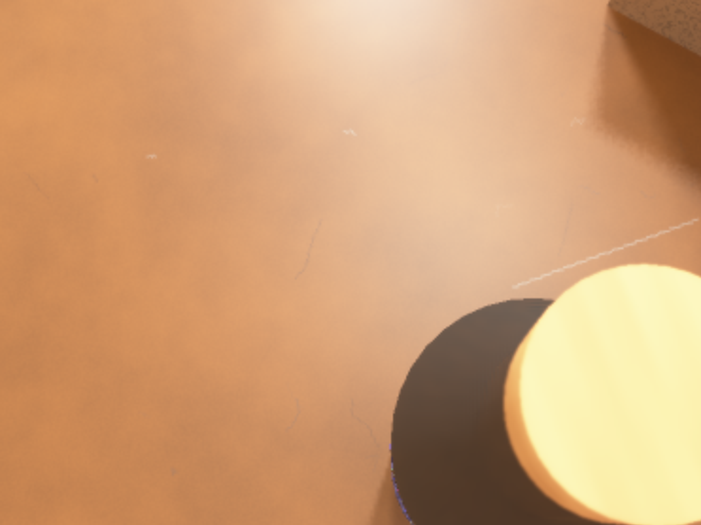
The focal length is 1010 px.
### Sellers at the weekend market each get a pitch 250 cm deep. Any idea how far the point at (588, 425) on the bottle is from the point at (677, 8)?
27.7 cm

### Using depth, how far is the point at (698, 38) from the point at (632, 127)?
4 cm

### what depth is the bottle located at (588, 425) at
11.3 cm

